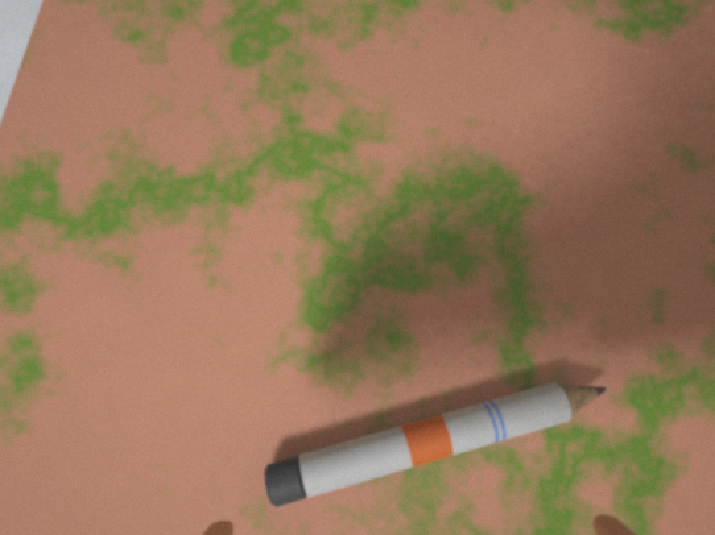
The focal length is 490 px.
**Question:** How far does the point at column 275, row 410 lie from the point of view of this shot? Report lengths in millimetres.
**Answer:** 136

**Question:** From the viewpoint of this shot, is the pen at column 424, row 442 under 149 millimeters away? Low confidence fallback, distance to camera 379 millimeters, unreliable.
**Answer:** yes

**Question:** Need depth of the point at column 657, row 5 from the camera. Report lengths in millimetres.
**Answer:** 166

